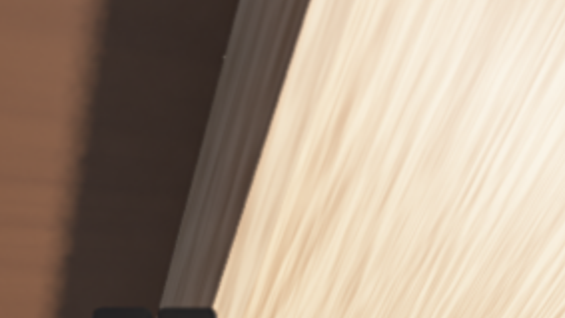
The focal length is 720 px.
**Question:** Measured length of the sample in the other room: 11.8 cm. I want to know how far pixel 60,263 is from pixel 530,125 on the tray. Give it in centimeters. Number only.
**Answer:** 10.6

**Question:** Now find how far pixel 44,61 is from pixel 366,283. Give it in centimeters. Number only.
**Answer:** 10

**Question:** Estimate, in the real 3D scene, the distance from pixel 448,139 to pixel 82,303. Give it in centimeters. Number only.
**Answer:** 8.6

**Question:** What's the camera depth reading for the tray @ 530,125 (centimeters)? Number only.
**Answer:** 16.5

